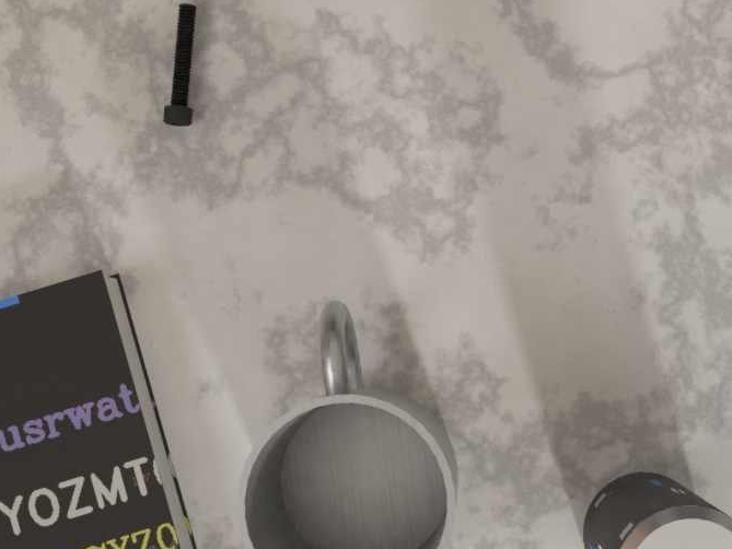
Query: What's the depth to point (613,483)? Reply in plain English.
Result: Point (613,483) is at a depth of 575 millimeters.
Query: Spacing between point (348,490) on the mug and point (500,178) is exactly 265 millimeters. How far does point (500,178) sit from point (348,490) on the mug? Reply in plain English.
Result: The Euclidean distance from point (348,490) on the mug to point (500,178) measures 265 millimeters.
